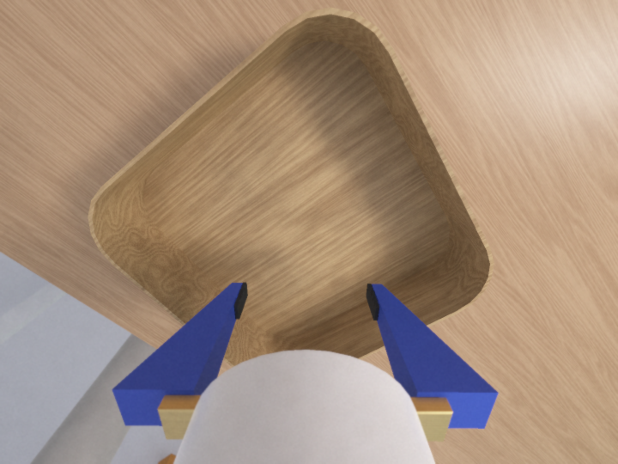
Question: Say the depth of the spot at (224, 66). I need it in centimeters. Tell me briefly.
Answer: It's about 17.5 cm away.

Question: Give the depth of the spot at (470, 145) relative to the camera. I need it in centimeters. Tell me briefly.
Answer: The spot at (470, 145) sits about 19.5 cm away.

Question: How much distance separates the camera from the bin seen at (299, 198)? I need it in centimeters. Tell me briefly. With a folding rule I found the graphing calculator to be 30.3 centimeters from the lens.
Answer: The camera is 20.8 cm from the bin seen at (299, 198).

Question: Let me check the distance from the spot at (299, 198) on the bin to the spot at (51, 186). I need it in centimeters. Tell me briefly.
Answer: That's roughly 18.7 cm.

